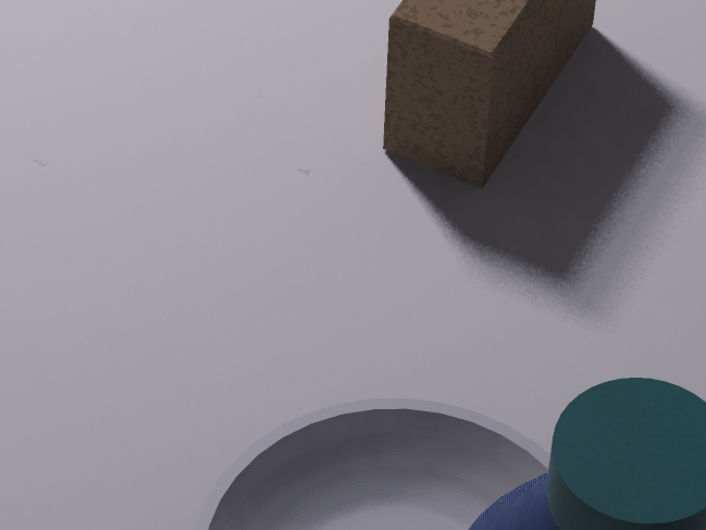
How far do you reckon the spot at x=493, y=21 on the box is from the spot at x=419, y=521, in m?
My estimate is 0.122 metres.
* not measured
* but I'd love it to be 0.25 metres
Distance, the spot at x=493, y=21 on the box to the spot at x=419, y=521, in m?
I'd say 0.122 metres.
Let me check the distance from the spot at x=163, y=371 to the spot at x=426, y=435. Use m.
roughly 0.068 metres
